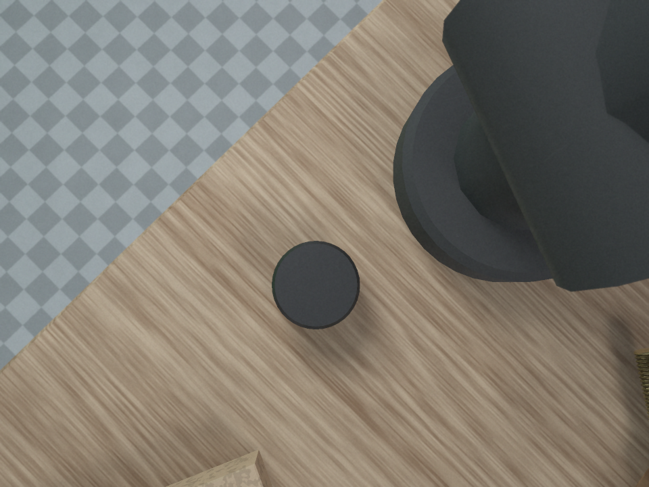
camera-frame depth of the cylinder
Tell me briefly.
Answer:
The camera is separated from the cylinder by 25.3 cm.
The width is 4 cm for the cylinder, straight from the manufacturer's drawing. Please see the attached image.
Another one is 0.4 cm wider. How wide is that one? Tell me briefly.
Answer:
It works out to 4.4 cm.
